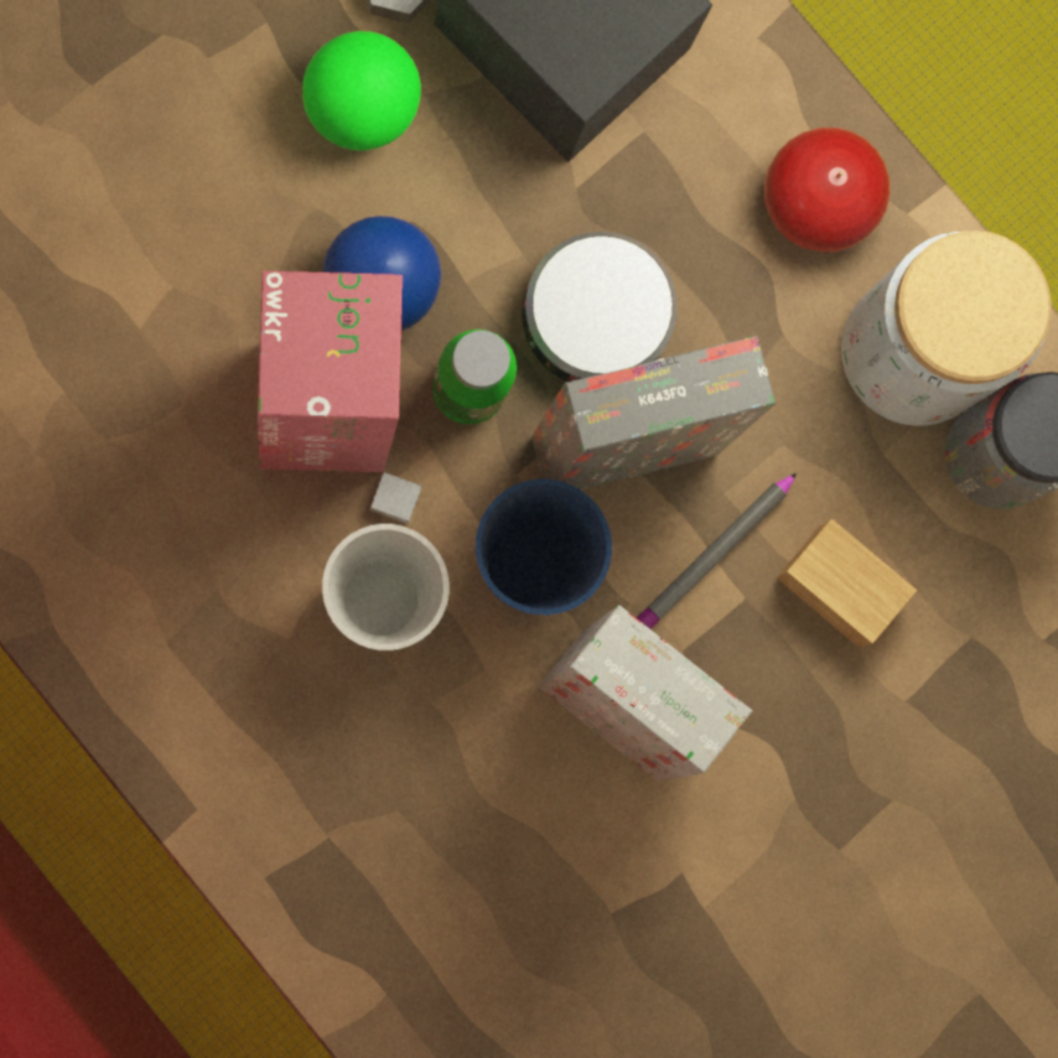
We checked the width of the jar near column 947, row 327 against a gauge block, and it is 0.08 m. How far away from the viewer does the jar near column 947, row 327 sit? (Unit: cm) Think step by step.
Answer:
True size = 8.0 cm (given)
Edges: (901, 261), (989, 393)
Apparent size = sqrt((989 - 901)^2 + (393 - 261)^2) = 159 px
Focal length ≈ 2890 px
Depth = focal length * true size / apparent size = 2890 * 8.0 / 159 = 145.4 cm
